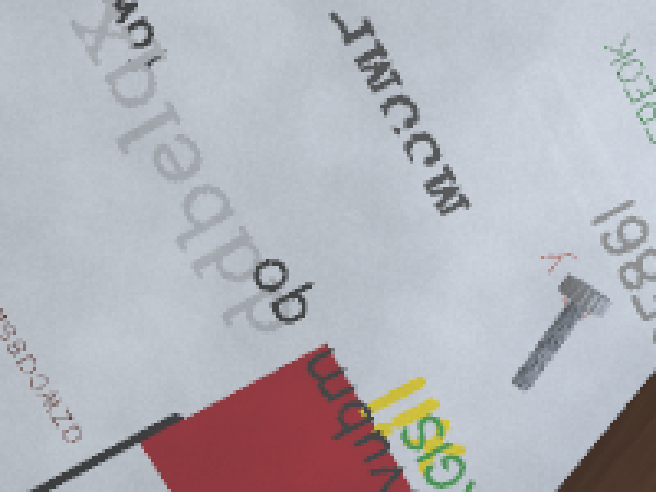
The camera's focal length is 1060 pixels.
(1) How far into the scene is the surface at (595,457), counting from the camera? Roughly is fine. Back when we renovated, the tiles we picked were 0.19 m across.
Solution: 0.22 m
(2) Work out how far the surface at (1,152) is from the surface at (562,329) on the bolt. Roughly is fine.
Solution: 0.11 m
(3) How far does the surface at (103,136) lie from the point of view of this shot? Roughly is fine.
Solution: 0.2 m
